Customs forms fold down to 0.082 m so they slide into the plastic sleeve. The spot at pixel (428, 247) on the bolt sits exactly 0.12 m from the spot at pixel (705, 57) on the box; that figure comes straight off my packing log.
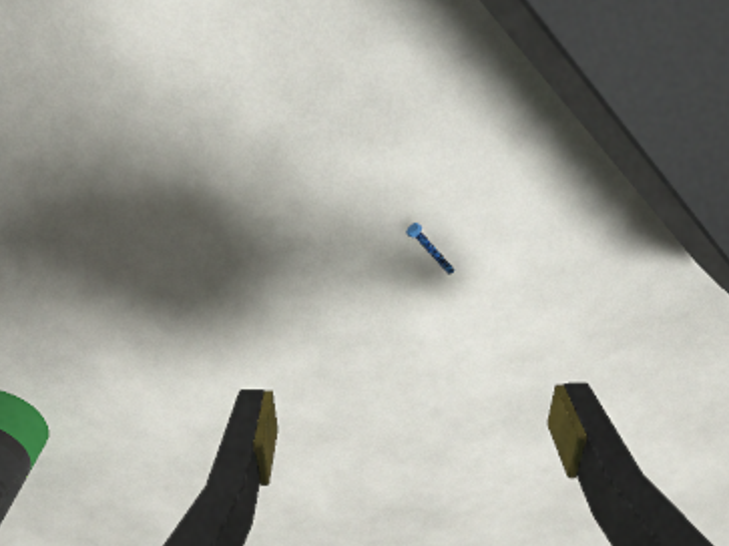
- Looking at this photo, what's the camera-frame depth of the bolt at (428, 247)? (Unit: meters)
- 0.213 m
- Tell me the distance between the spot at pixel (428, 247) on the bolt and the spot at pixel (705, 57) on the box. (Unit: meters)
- 0.12 m
